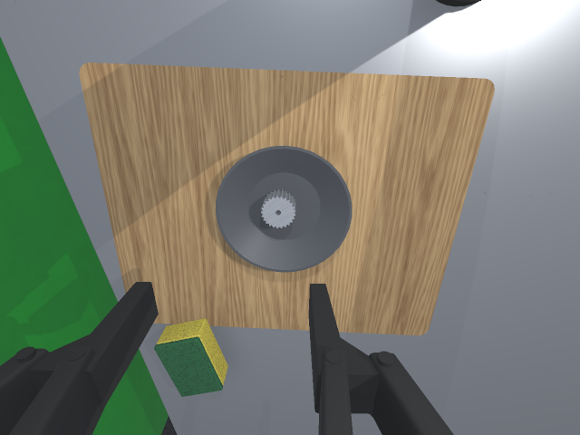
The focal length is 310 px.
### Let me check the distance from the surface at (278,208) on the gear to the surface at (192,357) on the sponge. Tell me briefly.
Straight line: 22.5 centimeters.

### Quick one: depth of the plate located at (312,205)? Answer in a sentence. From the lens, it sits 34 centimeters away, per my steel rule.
No need to estimate: it's 34 centimeters.

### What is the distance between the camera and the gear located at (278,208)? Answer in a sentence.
It's 31.8 centimeters away.

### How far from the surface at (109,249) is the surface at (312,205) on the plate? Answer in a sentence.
It comes to 25 centimeters.

